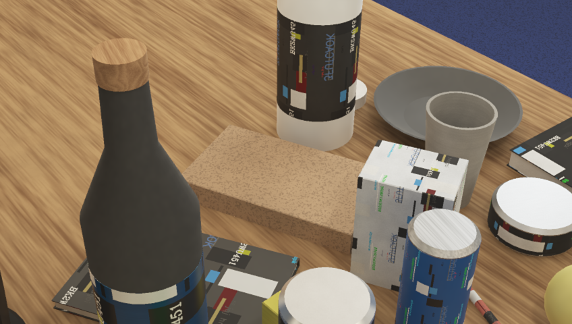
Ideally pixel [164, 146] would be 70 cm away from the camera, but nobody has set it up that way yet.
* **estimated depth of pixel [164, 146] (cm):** 88
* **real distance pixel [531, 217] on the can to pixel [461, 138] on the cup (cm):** 10
